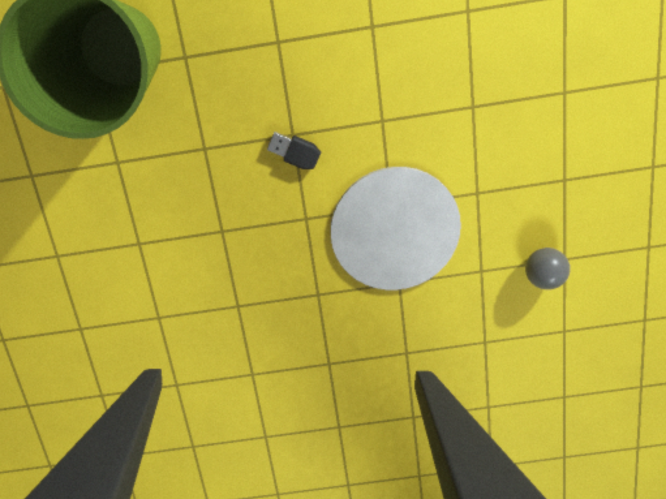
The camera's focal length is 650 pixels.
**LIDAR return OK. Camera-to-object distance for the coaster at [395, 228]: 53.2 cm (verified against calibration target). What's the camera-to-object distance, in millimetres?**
532

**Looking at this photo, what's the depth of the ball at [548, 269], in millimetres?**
524

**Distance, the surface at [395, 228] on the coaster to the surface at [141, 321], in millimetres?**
233

